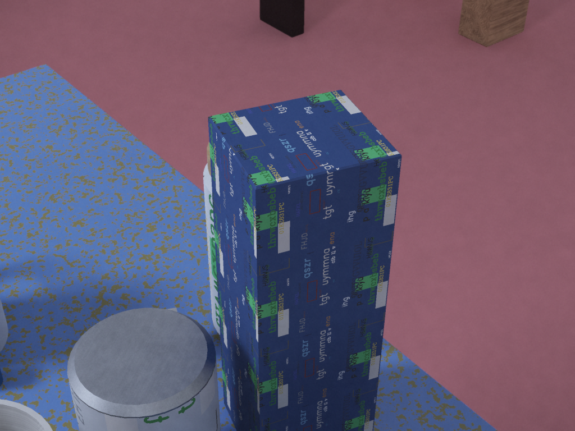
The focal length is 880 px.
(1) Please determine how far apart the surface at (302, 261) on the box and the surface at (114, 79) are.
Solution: about 2350 mm
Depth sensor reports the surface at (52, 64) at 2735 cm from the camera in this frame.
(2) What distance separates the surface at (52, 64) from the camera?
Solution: That 2735 cm doesn't fit this picture. I'd estimate 2735 mm.
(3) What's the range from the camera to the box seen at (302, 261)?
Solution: about 414 mm
